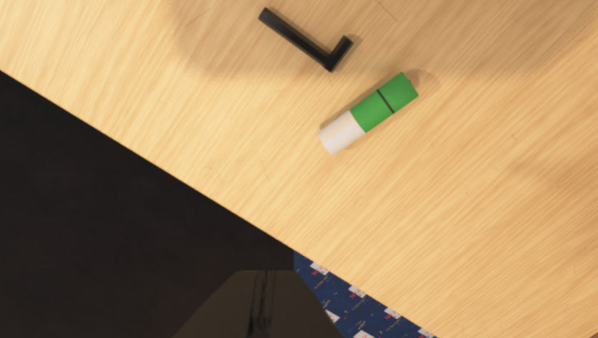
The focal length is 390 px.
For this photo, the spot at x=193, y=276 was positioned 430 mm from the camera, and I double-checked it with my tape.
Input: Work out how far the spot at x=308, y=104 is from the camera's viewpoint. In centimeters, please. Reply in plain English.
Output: The depth is 14.5 centimetres.
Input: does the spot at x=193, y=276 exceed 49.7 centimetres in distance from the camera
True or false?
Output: False.
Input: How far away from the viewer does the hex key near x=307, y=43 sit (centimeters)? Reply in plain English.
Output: It's 13.1 centimetres away.
